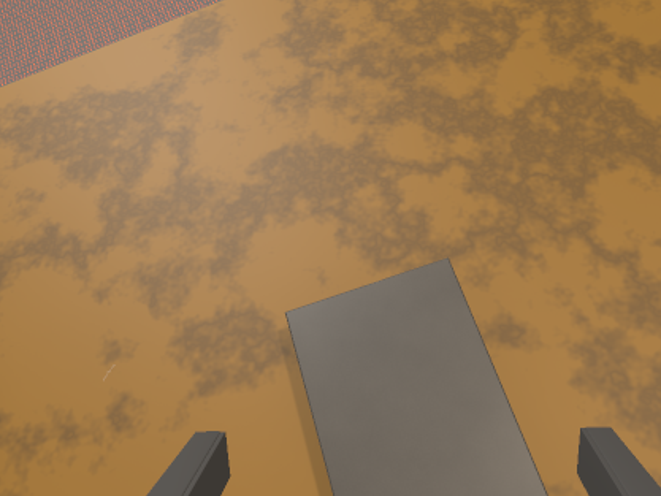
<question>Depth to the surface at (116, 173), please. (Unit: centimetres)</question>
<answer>Around 37.6 centimetres.</answer>
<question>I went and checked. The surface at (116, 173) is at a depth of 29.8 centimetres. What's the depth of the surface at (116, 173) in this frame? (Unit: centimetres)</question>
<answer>29.8 centimetres.</answer>
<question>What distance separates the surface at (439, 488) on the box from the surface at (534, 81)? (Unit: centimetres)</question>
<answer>Around 20 centimetres.</answer>
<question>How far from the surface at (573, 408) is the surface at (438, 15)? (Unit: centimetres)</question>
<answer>Around 21.7 centimetres.</answer>
